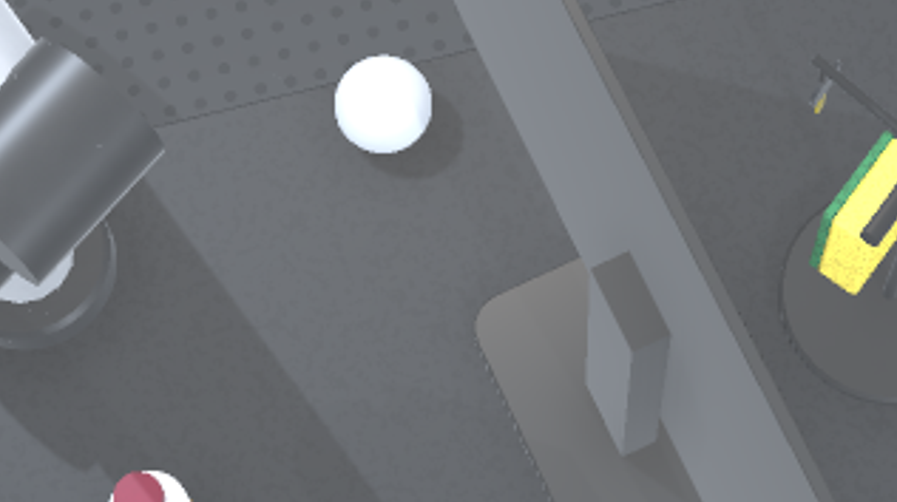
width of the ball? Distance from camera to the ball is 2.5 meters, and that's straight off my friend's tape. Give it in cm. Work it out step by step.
Depth ≈ 250.0 cm (given)
Edges: (336, 104), (430, 104)
Span in the image = 430 − 336 = 94 px
Focal length ≈ 2700 px
True span = depth × span in the image ÷ focal length = 250.0 × 94 ÷ 2700 = 8.7 cm
